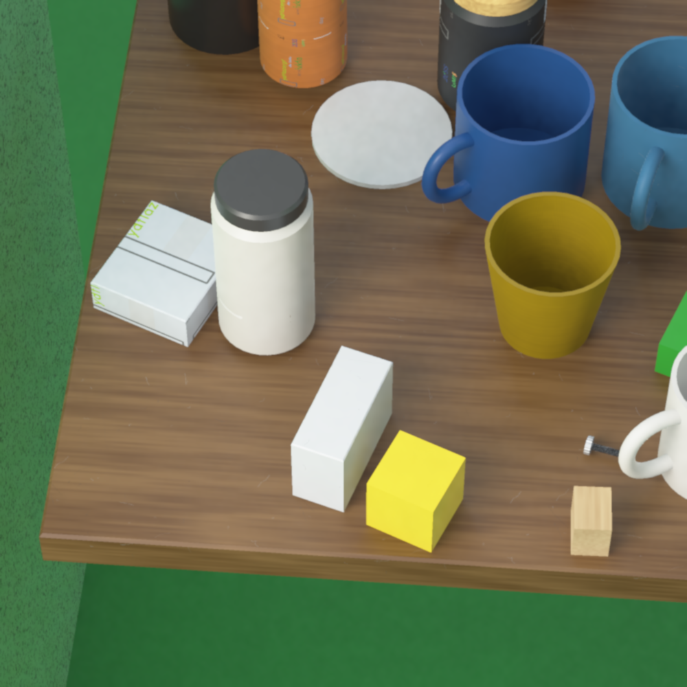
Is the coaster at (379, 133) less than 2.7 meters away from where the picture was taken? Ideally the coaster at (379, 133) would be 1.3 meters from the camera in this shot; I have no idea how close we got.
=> Yep
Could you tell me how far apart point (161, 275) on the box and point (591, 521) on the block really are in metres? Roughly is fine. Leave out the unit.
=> 0.3
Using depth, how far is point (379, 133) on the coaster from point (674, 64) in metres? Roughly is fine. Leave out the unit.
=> 0.2
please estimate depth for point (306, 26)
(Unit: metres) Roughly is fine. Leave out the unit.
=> 1.7
